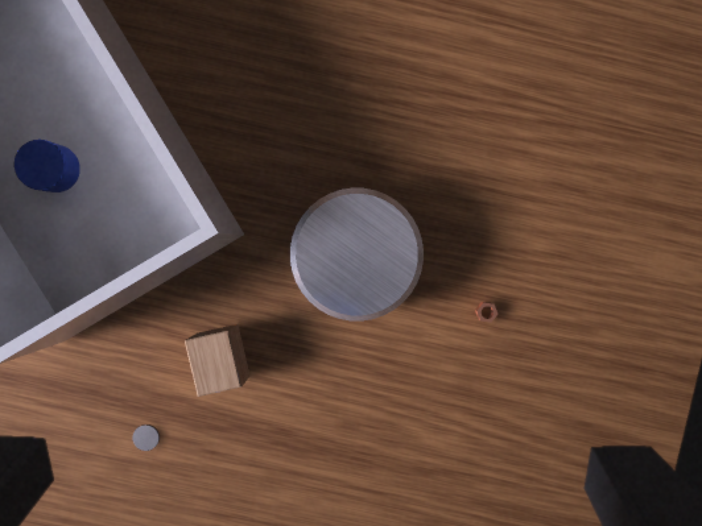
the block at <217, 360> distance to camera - 36.3 cm
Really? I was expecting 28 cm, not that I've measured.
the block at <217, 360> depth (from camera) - 36.3 cm
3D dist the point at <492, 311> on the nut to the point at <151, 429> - 24.9 cm
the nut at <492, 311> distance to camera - 38.7 cm
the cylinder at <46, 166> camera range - 36.6 cm
